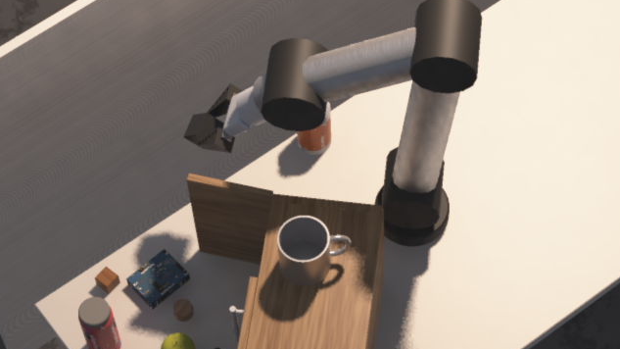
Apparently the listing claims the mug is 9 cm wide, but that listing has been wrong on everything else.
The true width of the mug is 11 cm.
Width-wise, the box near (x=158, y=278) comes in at 9 cm.
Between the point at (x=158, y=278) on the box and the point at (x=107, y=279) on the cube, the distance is 9 cm.
